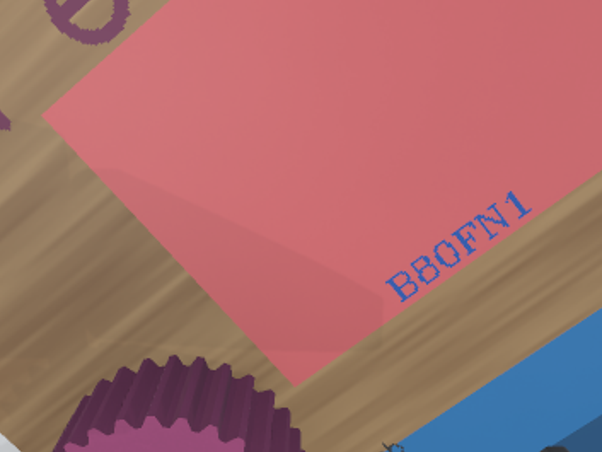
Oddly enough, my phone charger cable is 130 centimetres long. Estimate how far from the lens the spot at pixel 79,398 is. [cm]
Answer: about 17 centimetres
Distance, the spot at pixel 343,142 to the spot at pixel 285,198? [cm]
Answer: about 1.7 centimetres
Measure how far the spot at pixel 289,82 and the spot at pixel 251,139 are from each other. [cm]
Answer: about 1.4 centimetres
